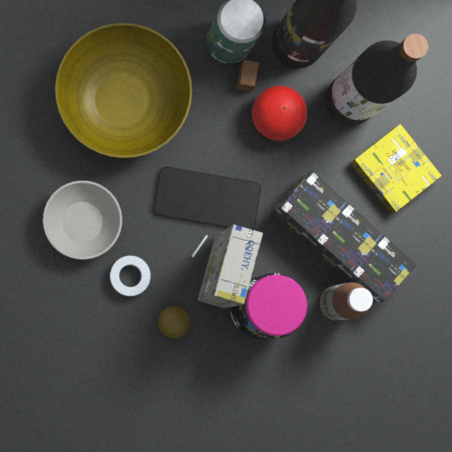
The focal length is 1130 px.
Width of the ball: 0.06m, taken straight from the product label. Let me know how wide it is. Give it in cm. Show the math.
Physical size = 6.0 cm (given)
Answer: 6.0 cm
